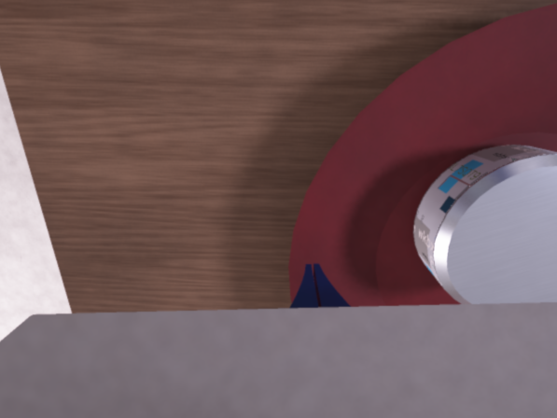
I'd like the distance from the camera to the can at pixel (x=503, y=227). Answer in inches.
Measured from the camera, the can at pixel (x=503, y=227) is 5.4 inches away.
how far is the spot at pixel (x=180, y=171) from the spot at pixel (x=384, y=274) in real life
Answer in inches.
Straight-line distance, the spot at pixel (x=384, y=274) to the spot at pixel (x=180, y=171): 5.5 inches.
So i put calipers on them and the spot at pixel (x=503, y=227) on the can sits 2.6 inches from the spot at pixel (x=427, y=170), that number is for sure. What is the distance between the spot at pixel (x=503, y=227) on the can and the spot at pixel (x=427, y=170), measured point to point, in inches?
From the spot at pixel (x=503, y=227) on the can to the spot at pixel (x=427, y=170) it is 2.6 inches.
